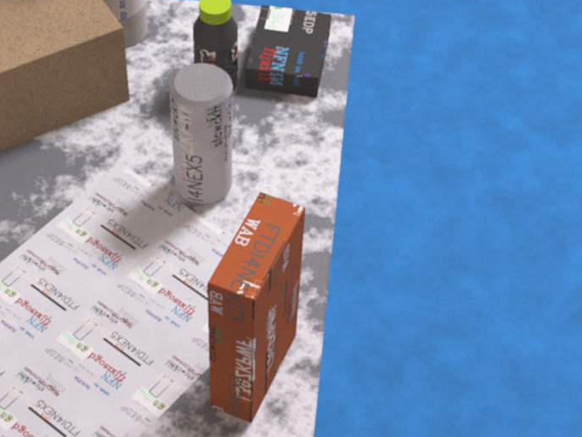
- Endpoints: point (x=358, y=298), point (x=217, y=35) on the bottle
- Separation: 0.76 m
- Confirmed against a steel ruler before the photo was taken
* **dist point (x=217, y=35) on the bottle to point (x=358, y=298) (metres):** 0.76
